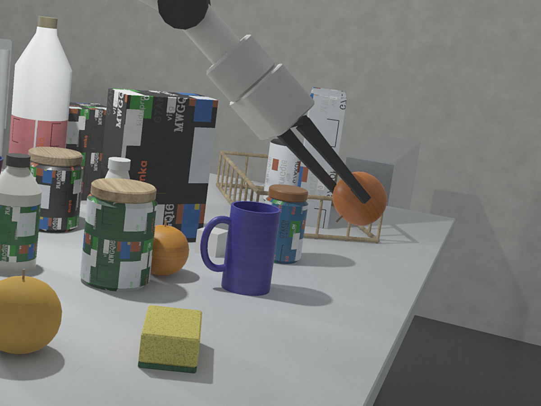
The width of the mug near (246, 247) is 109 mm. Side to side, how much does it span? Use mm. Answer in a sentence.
The width across the mug near (246, 247) works out to 109 mm.
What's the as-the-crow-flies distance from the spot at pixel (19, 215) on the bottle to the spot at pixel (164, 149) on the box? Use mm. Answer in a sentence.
Going straight from the spot at pixel (19, 215) on the bottle to the spot at pixel (164, 149) on the box covers 311 mm.
